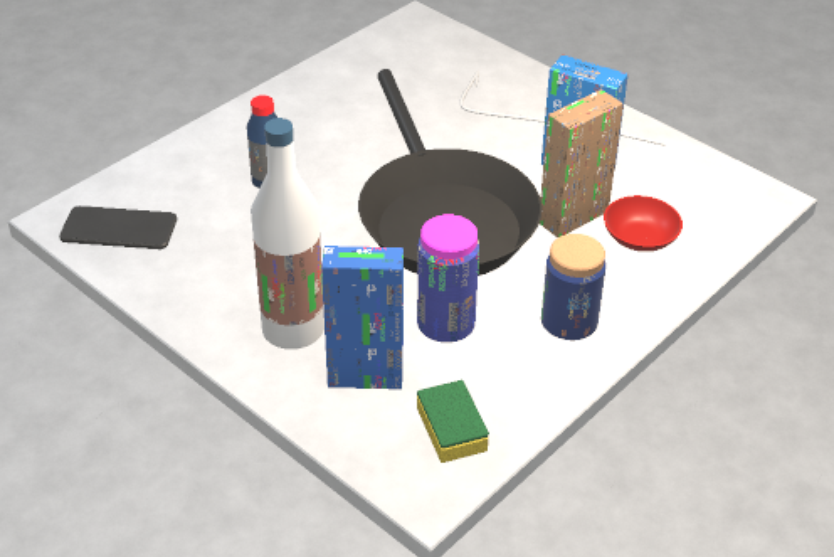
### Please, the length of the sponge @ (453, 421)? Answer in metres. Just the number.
0.1

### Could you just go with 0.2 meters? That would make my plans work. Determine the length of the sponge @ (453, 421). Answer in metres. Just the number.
0.1

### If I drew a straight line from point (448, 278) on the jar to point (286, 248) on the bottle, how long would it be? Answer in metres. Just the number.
0.2

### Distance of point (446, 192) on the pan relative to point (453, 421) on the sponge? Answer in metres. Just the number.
0.4

